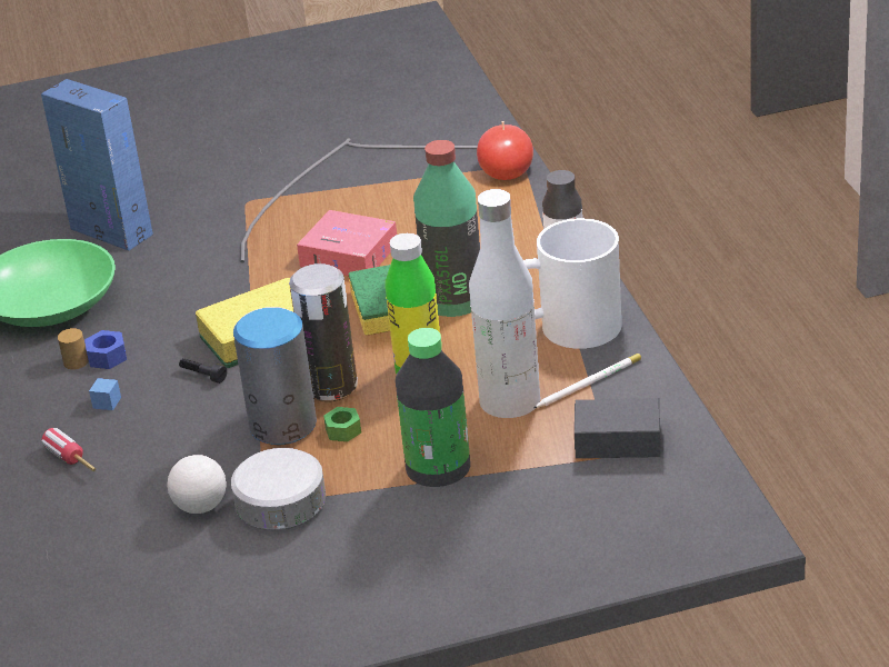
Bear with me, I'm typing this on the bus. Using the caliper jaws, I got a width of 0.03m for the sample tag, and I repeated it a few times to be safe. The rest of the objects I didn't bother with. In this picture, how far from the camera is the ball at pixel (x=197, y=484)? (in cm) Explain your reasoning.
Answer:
Actual size ≈ 5.2 cm
Edges: (176, 504), (216, 464)
Apparent size = √((216 - 176)² + (504 - 464)²) = 57 px
Focal length ≈ 2030 px
Depth = focal length × actual size / apparent size = 2030 × 5.2 / 57 = 185.2 cm
